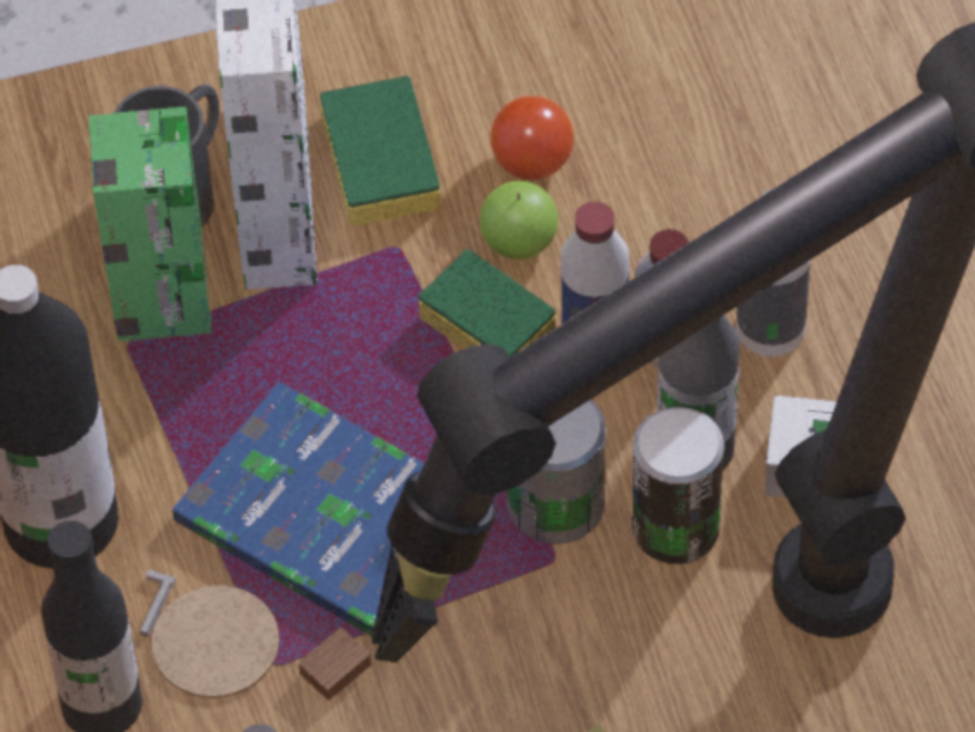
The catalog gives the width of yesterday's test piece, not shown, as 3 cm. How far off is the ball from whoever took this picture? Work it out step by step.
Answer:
Physical span ≈ 6.4 cm
Edges: (491, 137), (573, 137)
Span in pixels = 573 − 491 = 82 px
Focal length ≈ 4350 px
Depth = focal length × physical span / span in pixels = 4350 × 6.4 / 82 = 339.5 cm
